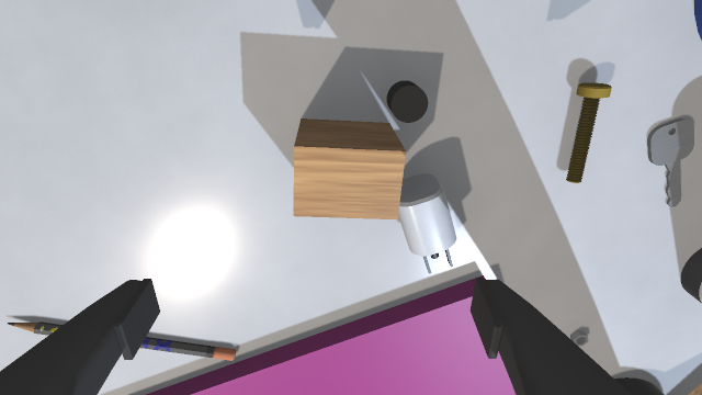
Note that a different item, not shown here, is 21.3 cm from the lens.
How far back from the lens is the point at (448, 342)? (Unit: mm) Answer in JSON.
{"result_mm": 281}
